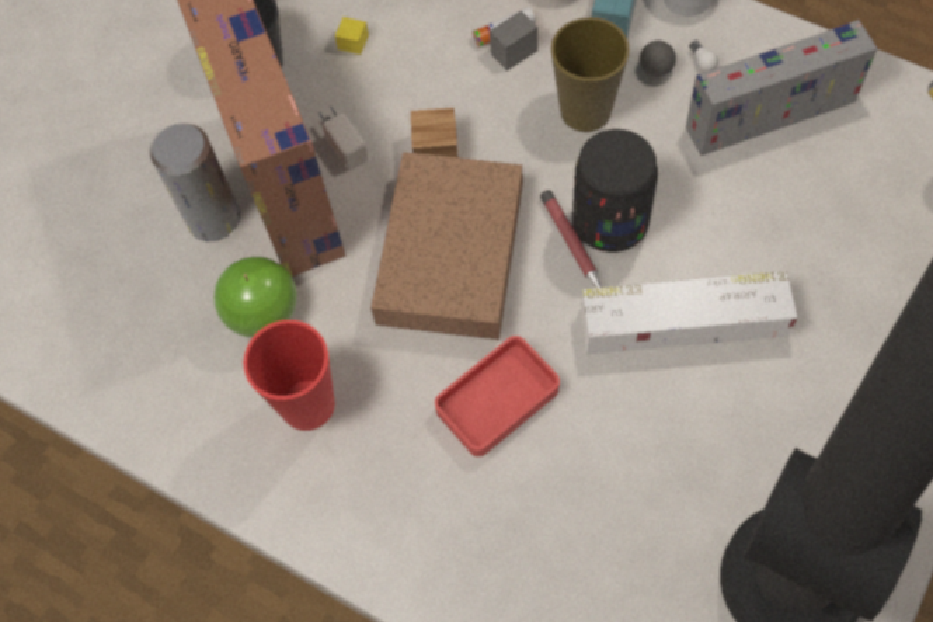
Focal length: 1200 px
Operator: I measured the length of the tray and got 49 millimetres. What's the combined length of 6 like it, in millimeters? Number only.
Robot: 294
